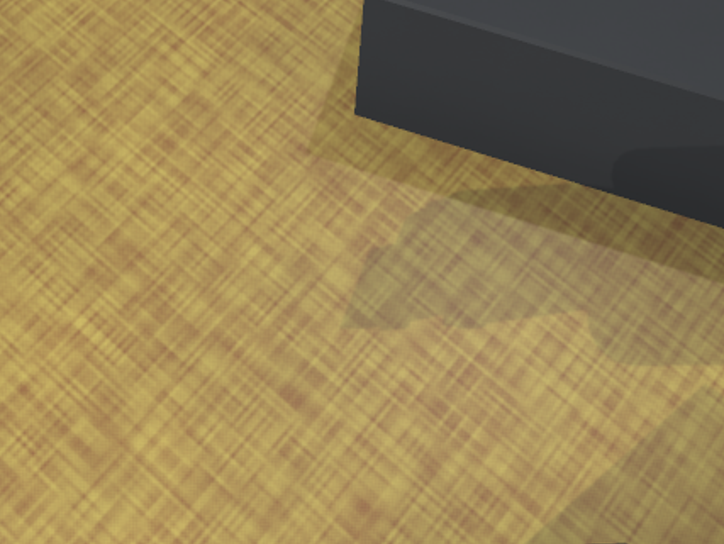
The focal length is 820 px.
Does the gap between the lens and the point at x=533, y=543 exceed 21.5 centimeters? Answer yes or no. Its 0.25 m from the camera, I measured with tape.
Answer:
yes
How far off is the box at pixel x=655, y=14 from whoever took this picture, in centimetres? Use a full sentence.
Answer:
The z-distance from the camera to the box at pixel x=655, y=14 is 21.6 centimeters.
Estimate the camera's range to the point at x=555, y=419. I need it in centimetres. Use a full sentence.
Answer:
Relative to the camera, the point at x=555, y=419 sits at a depth of 26 centimeters.
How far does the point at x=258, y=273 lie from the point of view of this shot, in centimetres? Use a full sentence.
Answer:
In camera coordinates, the point at x=258, y=273 has a depth of 26.8 centimeters.
